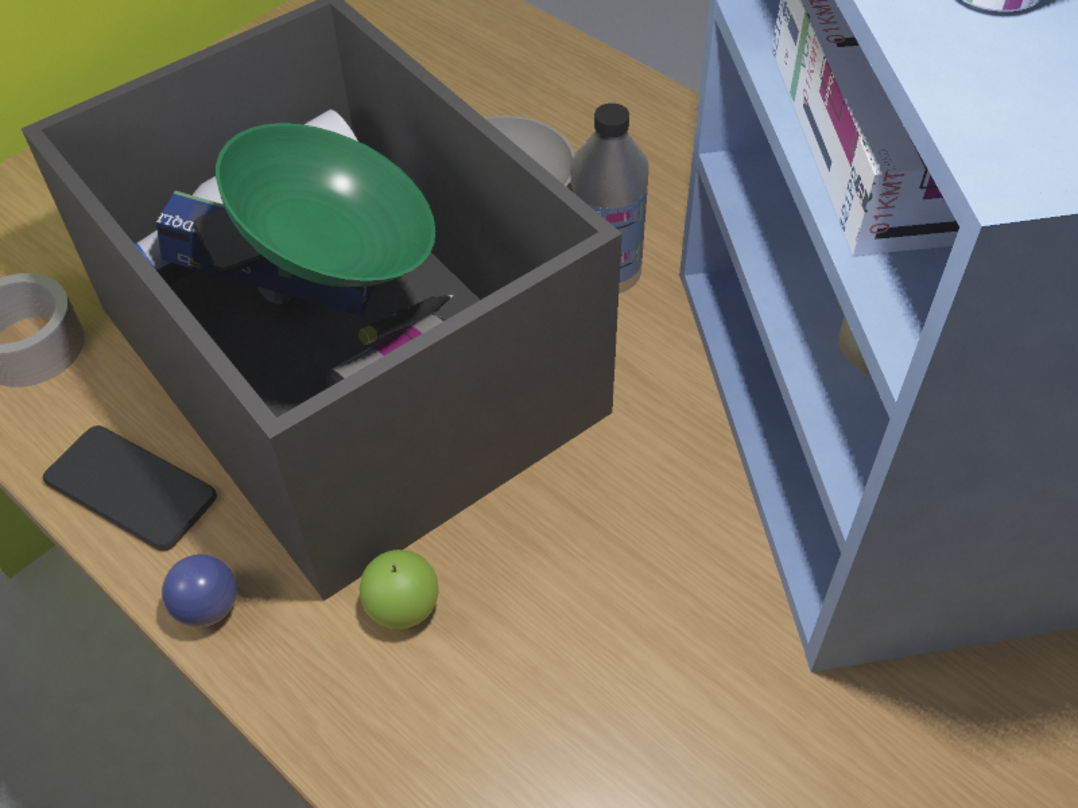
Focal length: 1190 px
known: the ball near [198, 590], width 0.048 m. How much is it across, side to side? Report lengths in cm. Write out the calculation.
Actual span: about 4.8 cm (your figure)
So the width is 4.8 cm.
